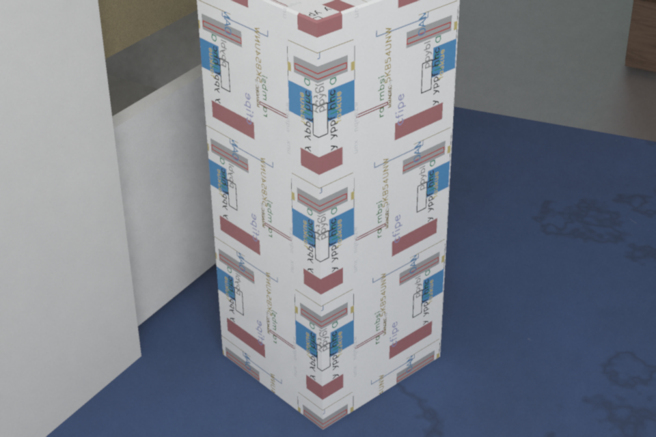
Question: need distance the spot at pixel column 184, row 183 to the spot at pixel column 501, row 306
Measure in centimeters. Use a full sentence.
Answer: The 3D distance between the spot at pixel column 184, row 183 and the spot at pixel column 501, row 306 comes to 16.5 cm.

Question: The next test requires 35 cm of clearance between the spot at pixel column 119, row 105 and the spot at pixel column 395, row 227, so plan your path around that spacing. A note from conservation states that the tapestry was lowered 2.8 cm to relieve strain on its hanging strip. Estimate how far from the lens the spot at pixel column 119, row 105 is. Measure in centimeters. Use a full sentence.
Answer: The z-distance from the camera to the spot at pixel column 119, row 105 is 73.1 cm.

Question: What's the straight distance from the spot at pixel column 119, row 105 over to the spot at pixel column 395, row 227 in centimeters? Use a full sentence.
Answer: A straight line from the spot at pixel column 119, row 105 to the spot at pixel column 395, row 227 would be 32.1 cm long.

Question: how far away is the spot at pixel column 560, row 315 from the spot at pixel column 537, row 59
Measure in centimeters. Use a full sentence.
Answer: Between the spot at pixel column 537, row 59 and the spot at pixel column 560, row 315, the distance is 204.7 cm.

